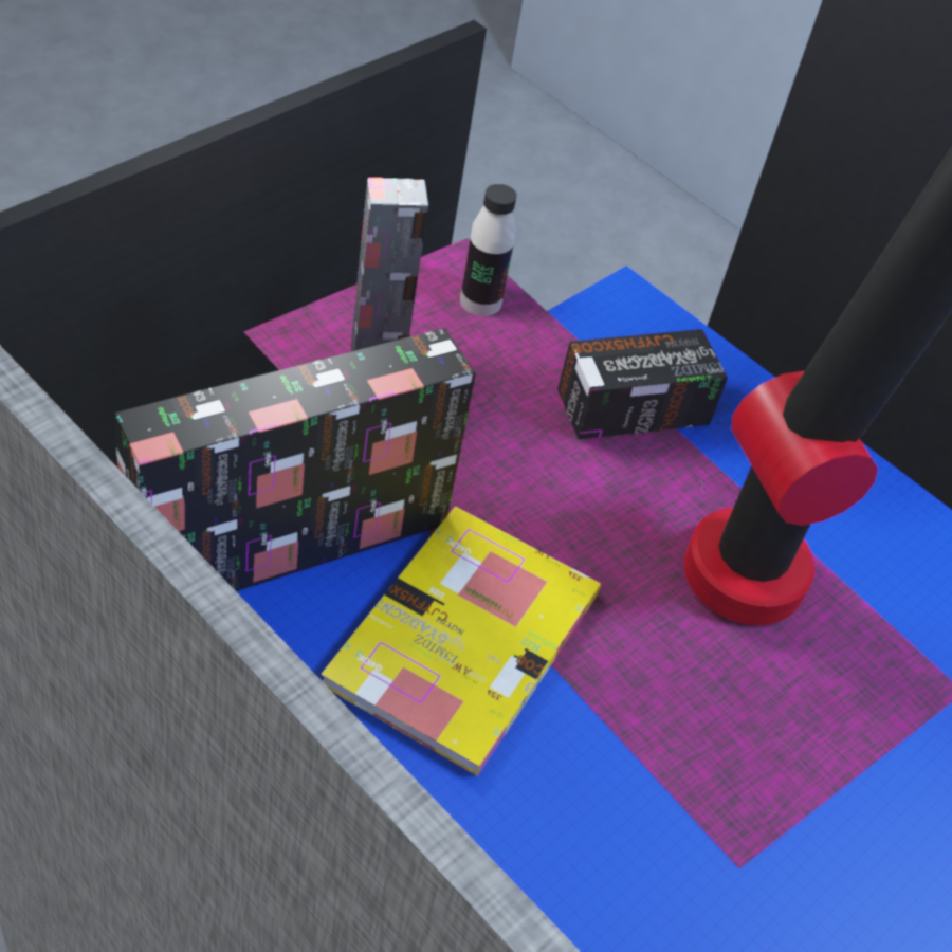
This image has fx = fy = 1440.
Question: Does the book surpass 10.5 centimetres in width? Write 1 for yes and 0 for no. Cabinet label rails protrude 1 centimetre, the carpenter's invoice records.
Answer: 1

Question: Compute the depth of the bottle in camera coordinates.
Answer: 138.1 centimetres

